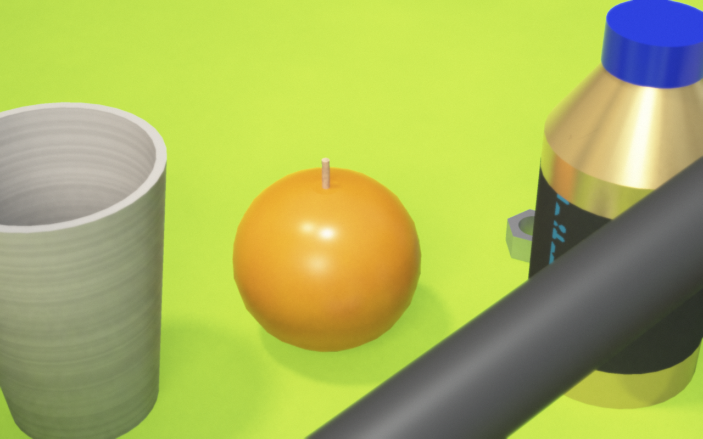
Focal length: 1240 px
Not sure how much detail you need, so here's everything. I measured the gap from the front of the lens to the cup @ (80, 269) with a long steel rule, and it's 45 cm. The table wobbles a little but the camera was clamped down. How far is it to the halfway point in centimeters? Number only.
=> 22.5
